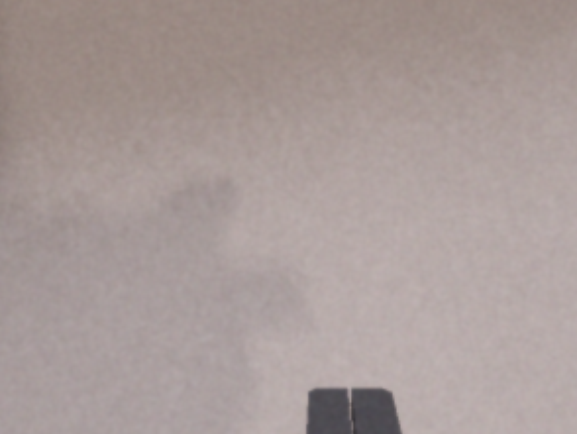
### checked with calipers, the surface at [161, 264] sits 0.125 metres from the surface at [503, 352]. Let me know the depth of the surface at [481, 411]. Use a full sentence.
Along the camera's viewing axis, the surface at [481, 411] is 0.291 metres out.

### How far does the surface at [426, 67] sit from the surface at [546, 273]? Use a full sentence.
Going straight from the surface at [546, 273] to the surface at [426, 67] covers 0.105 metres.

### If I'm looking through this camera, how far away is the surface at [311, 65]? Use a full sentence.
Relative to the camera, the surface at [311, 65] sits at a depth of 0.361 metres.

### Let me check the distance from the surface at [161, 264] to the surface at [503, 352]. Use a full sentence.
From the surface at [161, 264] to the surface at [503, 352] it is 0.125 metres.

